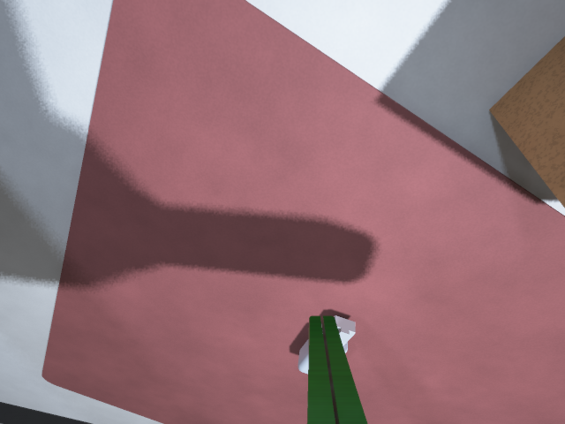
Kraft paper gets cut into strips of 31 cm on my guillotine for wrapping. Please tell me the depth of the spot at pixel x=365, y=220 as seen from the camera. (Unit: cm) 14.2 cm or so.
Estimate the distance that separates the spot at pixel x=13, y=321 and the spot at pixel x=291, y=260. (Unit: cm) I get 22.6 cm.
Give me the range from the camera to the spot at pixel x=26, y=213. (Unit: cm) Close to 17.3 cm.
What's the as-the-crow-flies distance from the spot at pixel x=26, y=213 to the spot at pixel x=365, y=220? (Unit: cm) About 16.6 cm.
